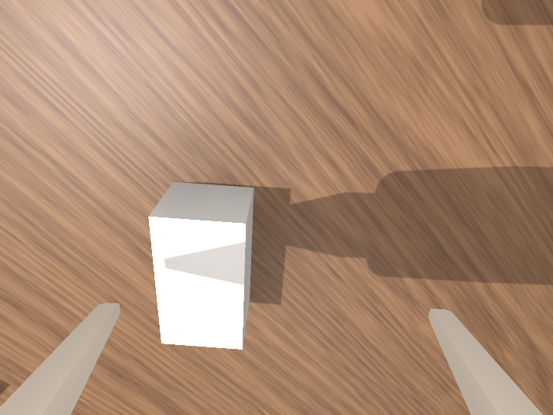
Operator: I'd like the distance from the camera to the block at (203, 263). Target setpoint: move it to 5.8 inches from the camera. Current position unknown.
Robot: Roughly 5.4 inches.
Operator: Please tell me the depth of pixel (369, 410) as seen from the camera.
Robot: Roughly 8.4 inches.
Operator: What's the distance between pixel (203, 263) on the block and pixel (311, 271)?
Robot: Roughly 2.2 inches.
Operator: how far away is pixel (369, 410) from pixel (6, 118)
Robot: Roughly 8.9 inches.
